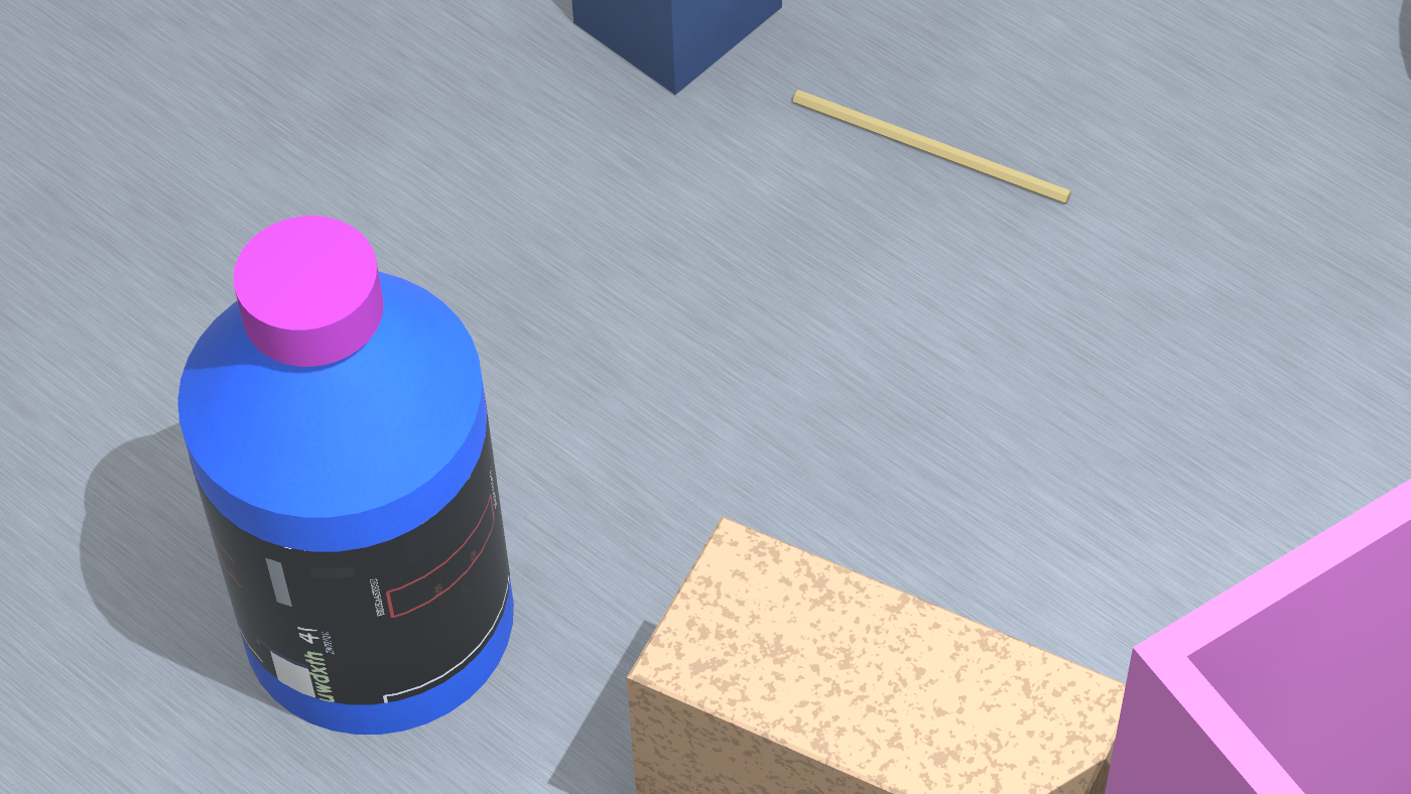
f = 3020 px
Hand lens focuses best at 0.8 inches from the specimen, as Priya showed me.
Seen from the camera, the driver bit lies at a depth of 32.4 inches.
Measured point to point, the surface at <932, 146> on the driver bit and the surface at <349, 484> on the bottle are 9.5 inches apart.
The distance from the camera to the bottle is 25.4 inches.
